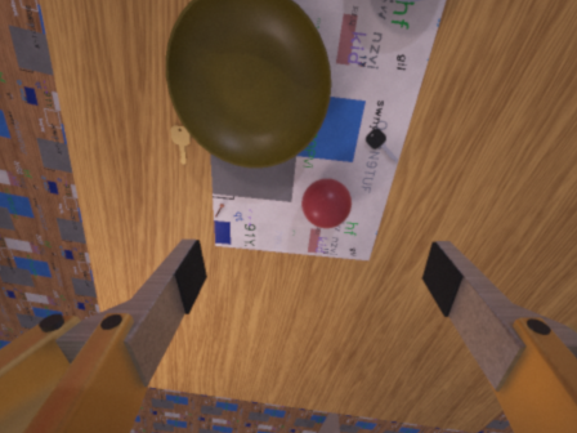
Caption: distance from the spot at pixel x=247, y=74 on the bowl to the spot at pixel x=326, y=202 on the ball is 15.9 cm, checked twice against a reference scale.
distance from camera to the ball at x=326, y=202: 29.5 cm
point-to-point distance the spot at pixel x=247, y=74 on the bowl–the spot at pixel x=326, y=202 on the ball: 15.9 cm
